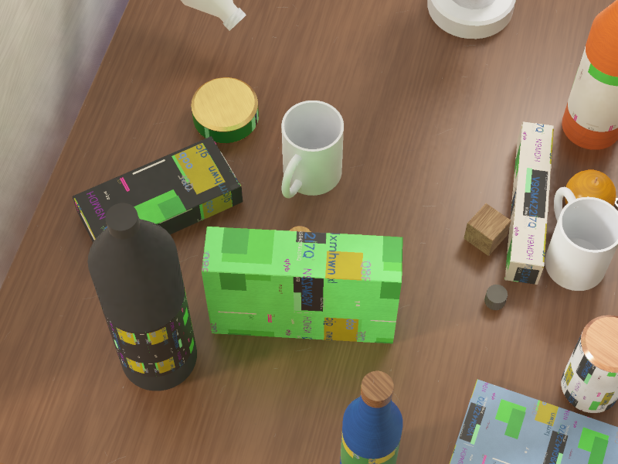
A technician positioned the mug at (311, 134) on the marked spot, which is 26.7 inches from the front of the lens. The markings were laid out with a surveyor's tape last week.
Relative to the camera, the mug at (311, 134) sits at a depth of 26.7 inches.
